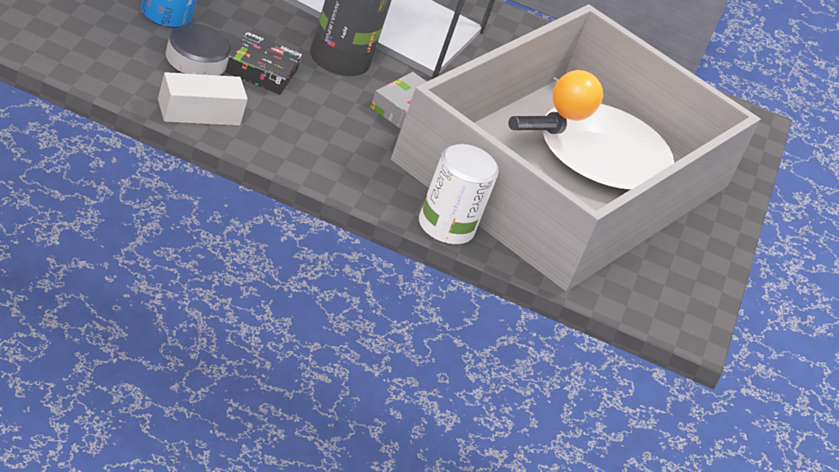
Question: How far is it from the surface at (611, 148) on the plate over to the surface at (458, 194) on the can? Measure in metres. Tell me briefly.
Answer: Close to 0.39 metres.

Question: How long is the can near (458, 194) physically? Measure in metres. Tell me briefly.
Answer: About 0.13 metres, I think.

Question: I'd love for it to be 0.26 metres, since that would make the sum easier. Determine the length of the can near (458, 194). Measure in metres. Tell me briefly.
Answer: Roughly 0.13 metres.

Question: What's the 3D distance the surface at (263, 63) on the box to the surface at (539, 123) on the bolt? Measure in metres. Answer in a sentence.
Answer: The distance is about 0.38 metres.

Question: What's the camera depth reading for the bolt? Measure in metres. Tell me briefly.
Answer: Roughly 2.6 metres.

